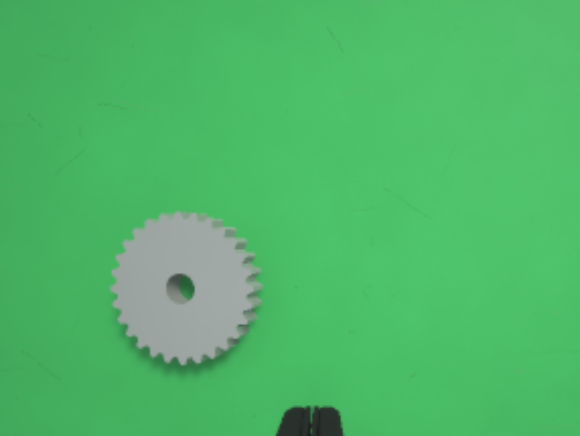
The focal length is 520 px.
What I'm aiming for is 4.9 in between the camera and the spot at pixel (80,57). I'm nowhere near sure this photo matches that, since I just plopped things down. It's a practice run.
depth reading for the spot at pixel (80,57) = 8.2 in
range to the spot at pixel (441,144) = 6.6 in
